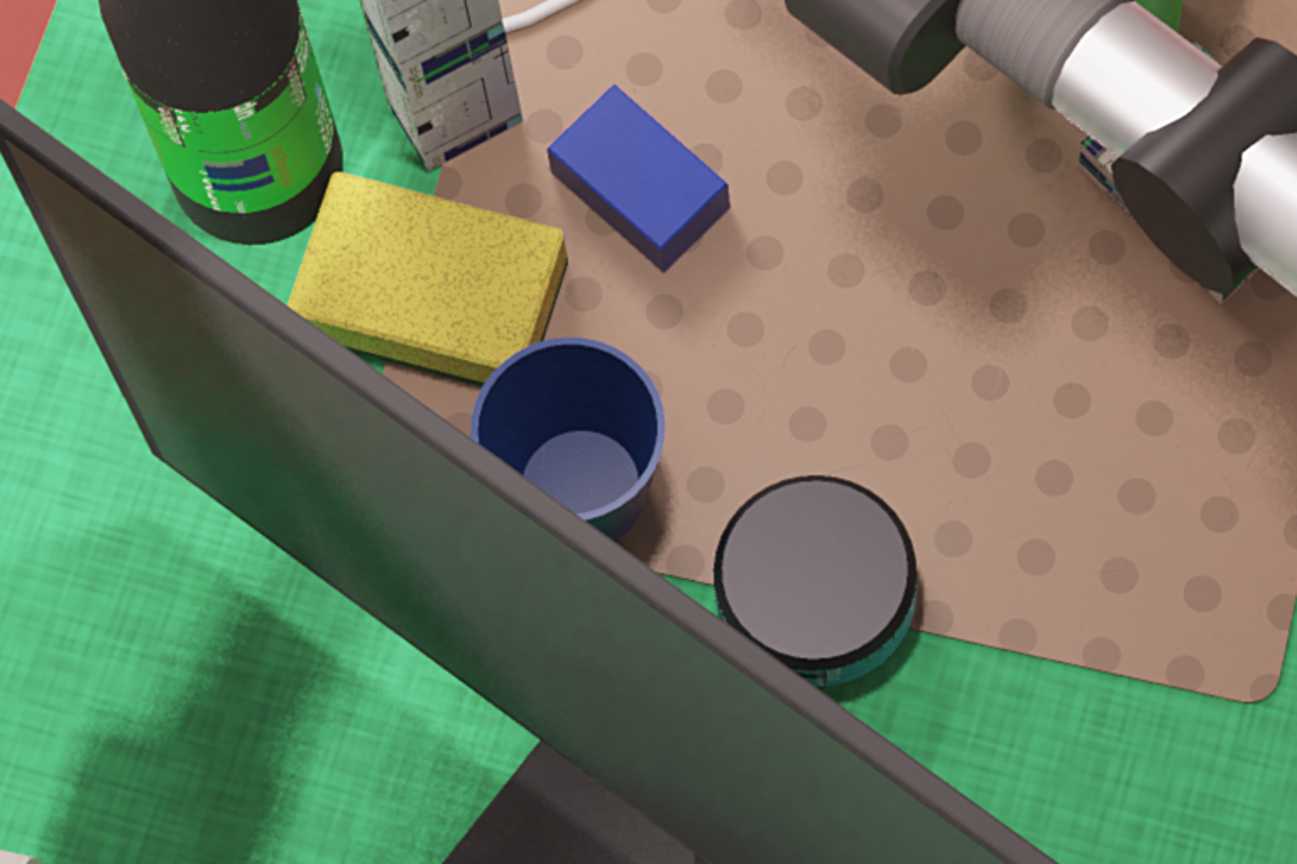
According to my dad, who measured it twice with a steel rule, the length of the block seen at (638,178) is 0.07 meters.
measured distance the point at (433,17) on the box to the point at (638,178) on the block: 0.13 meters.
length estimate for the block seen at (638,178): 0.07 meters.
